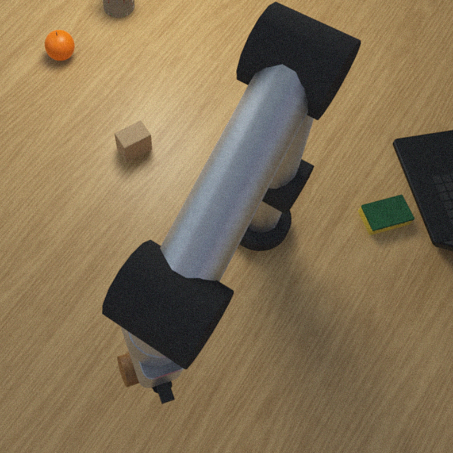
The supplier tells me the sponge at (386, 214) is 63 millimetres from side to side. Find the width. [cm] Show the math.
Physical size = 6.3 cm (given)
So the width is 6.3 cm.
